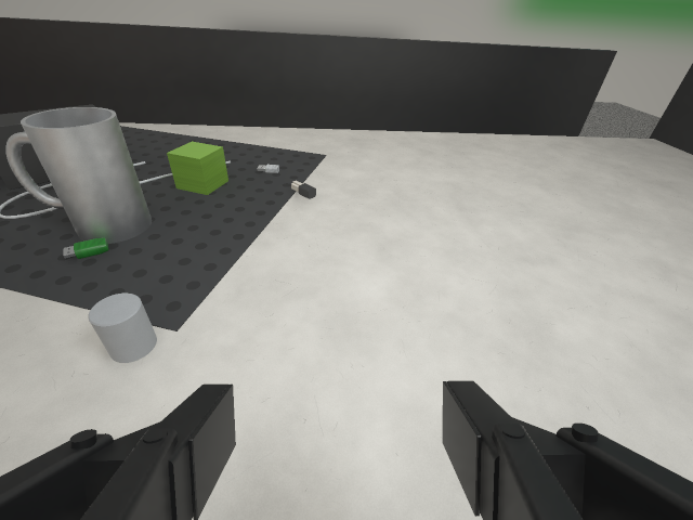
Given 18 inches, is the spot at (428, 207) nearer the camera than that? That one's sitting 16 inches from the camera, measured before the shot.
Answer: Yes.
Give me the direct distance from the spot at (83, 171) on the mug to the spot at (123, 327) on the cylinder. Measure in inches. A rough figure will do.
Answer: 6 inches.
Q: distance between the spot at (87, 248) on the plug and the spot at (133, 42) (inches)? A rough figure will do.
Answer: 26 inches.
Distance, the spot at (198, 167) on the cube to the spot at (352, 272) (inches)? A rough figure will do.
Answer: 9 inches.
